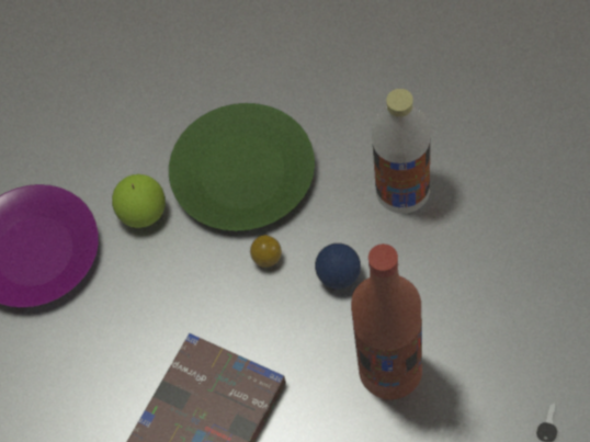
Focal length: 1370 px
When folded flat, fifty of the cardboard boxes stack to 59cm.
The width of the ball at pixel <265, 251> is 4cm.
